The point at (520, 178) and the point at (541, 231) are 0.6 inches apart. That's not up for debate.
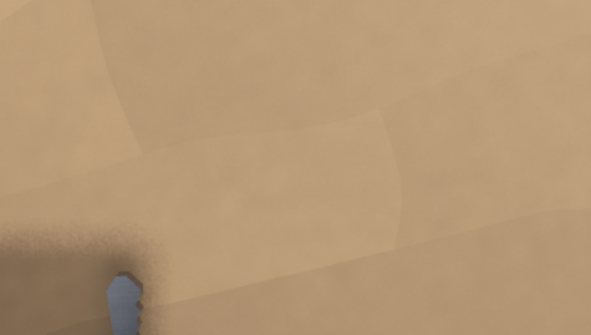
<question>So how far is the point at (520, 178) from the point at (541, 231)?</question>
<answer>0.6 inches</answer>
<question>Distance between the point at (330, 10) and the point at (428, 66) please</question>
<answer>1 inch</answer>
